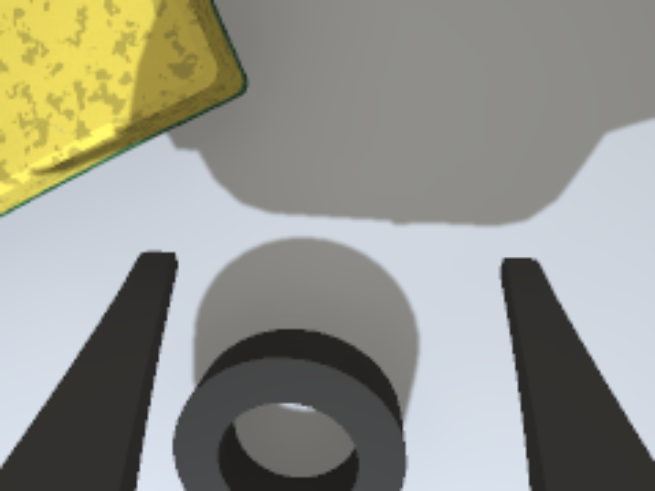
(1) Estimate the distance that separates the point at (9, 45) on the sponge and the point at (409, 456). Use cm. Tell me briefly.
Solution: Close to 13.4 cm.
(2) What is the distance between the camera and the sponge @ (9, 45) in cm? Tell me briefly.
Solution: Close to 10 cm.
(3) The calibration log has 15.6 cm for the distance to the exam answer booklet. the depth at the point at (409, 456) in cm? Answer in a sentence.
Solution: That's 14.7 cm.
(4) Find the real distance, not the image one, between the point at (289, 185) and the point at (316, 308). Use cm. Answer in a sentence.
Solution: I get 3 cm.
